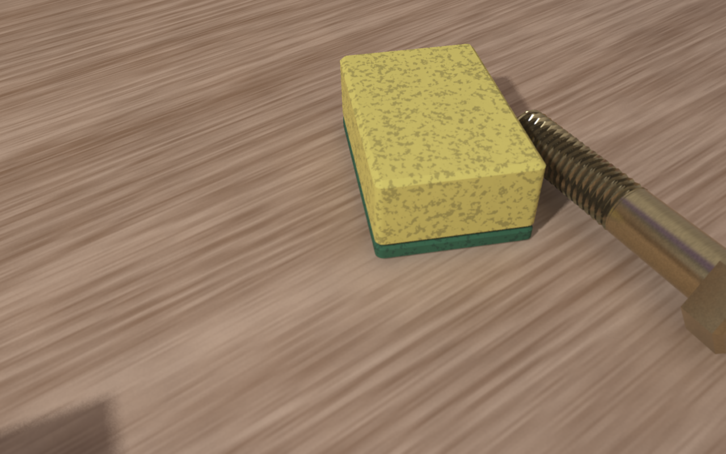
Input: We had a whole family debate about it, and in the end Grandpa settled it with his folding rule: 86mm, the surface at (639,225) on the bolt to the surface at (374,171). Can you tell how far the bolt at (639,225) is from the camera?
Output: 203mm
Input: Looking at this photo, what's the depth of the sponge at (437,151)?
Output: 212mm
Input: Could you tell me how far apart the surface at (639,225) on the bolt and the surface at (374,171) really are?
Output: 86mm
